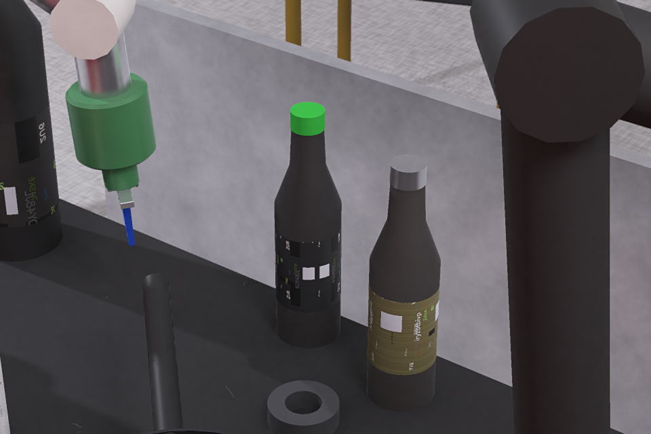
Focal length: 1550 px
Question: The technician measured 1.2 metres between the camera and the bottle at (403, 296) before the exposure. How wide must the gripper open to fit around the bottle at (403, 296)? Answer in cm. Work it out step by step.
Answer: Depth = 120.0 cm (from the question)
Endpoints: (369, 282), (439, 284)
Size in the image = √((439 − 369)² + (284 − 282)²) = 70 px
True size = depth × size in the image / focal length = 120.0 × 70 / 1550 = 5.4 cm
